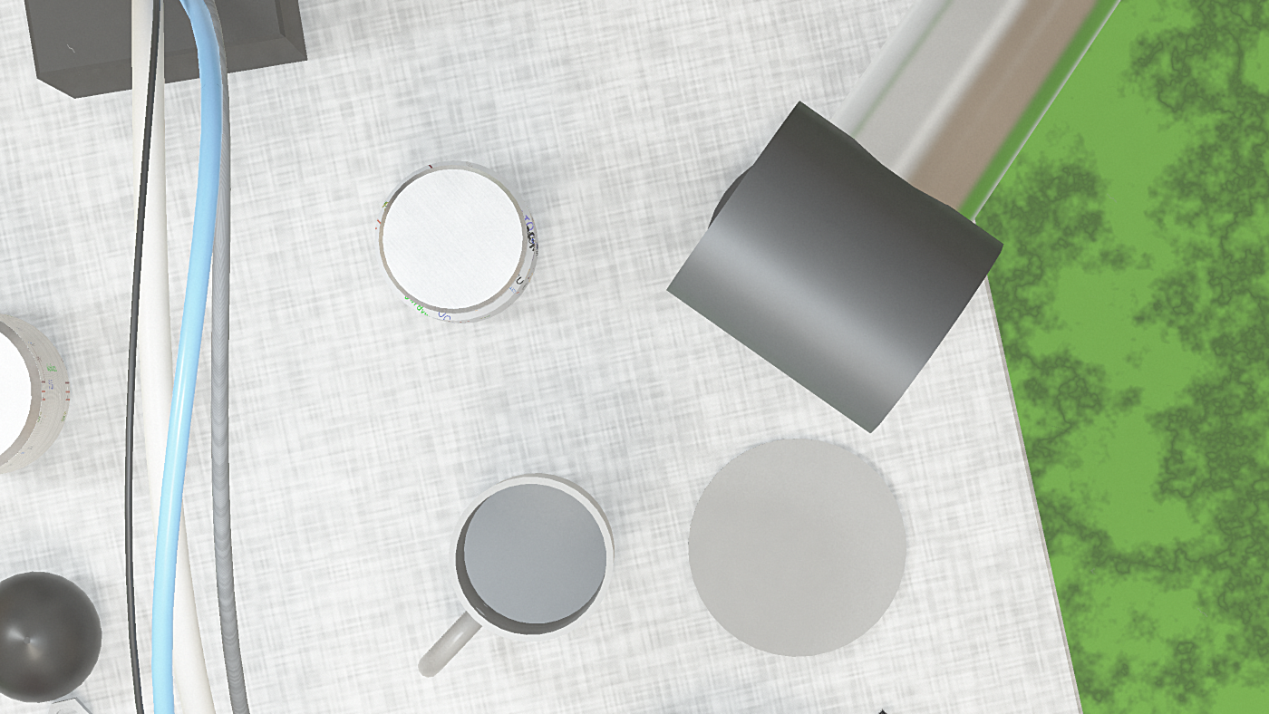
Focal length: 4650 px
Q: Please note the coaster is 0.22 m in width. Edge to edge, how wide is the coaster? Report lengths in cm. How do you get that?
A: Actual size ≈ 22.0 cm, as given
There's nothing to calculate: the width is 22.0 cm.
